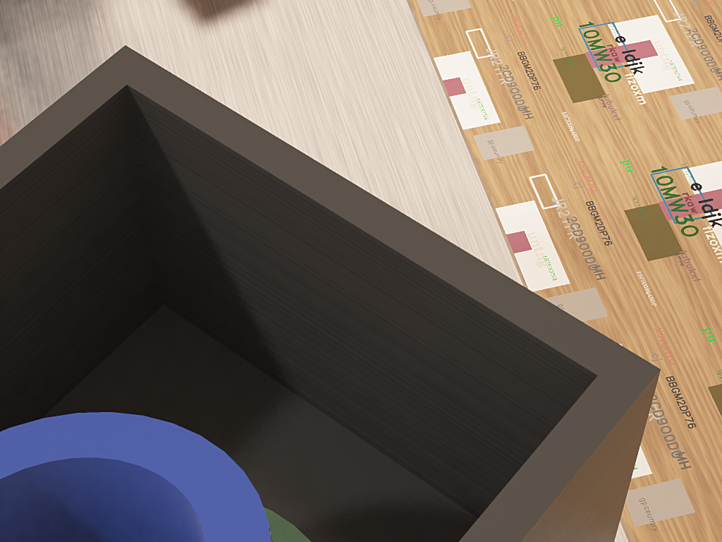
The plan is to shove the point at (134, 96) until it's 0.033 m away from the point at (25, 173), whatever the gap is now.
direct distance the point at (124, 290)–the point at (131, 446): 0.131 m
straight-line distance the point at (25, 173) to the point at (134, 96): 0.045 m
